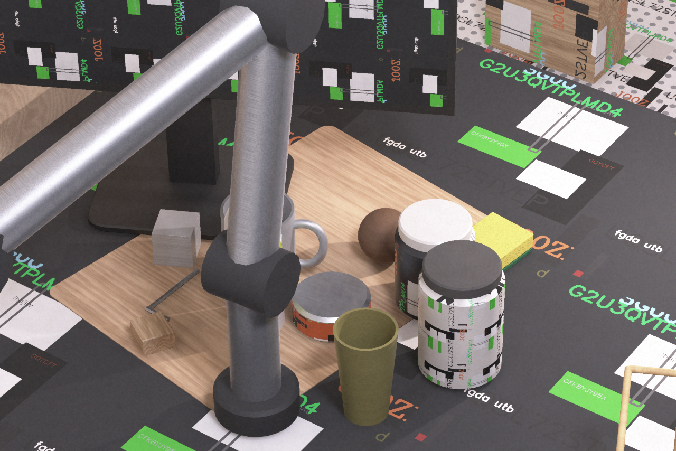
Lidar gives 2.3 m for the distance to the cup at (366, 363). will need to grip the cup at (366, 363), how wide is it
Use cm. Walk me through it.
Depth ≈ 230.0 cm (as stated)
Edges: (338, 370), (394, 362)
Size in pixels = √((394 - 338)² + (370 - 362)²) = 57 px
Focal length ≈ 2330 px
True size = depth · size in pixels / focal length = 230.0 · 57 / 2330 = 5.6 cm
